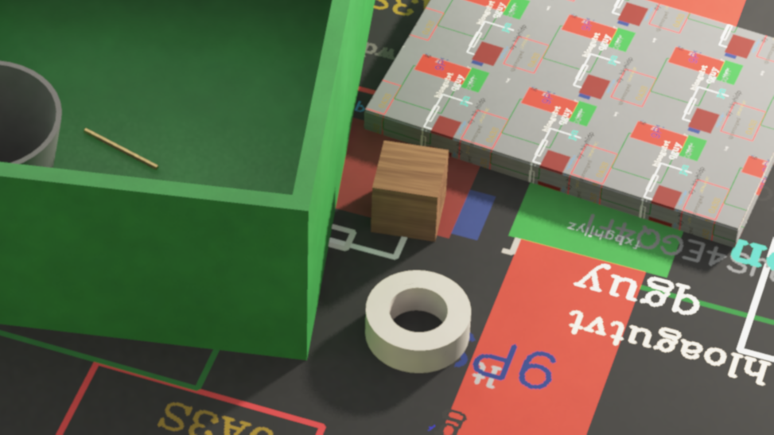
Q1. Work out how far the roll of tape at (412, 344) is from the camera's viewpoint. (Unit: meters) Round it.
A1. 1.6

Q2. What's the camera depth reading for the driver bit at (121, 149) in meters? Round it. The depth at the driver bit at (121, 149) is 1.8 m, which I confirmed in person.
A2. 1.8

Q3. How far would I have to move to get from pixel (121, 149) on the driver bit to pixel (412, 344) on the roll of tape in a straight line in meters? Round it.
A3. 0.2

